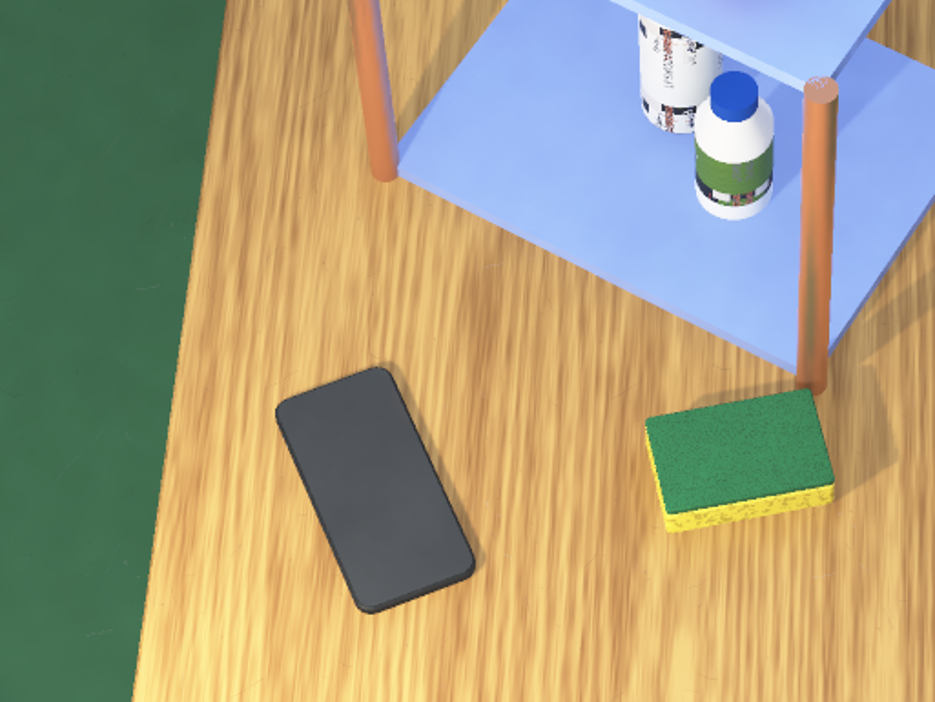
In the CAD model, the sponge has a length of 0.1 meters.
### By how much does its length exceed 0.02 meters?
0.08 meters

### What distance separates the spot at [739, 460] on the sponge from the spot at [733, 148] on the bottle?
about 0.19 meters

